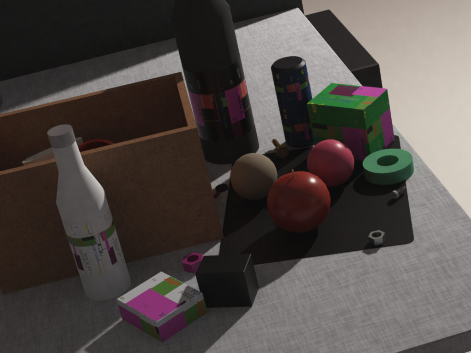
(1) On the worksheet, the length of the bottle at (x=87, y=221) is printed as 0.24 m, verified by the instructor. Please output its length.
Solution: 0.24 m
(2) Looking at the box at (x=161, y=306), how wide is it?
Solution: 0.08 m
